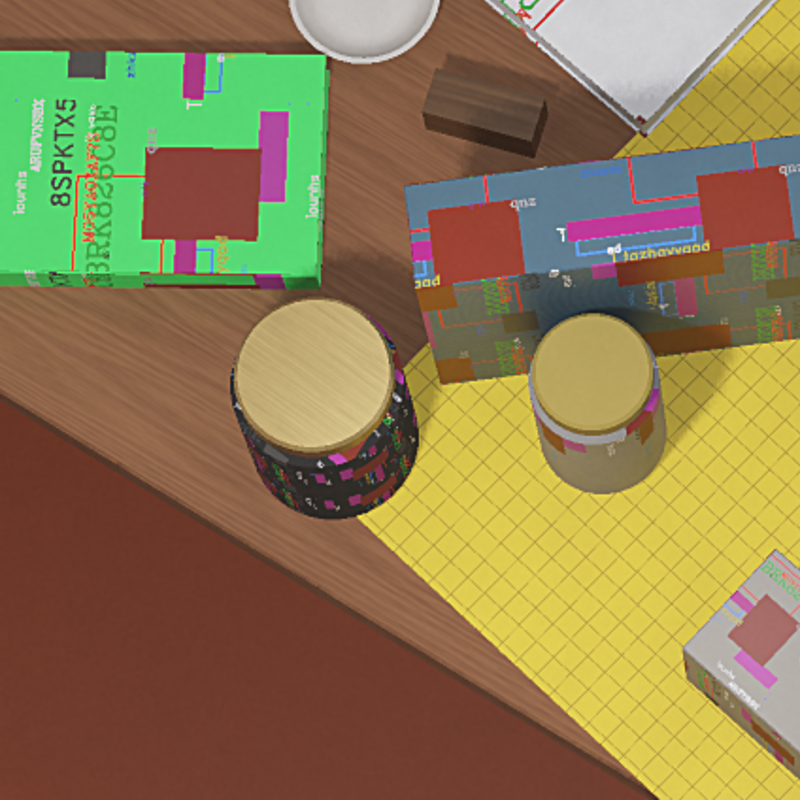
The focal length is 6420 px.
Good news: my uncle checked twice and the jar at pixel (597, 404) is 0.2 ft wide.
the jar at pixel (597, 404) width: 0.2 ft
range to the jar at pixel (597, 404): 10 ft
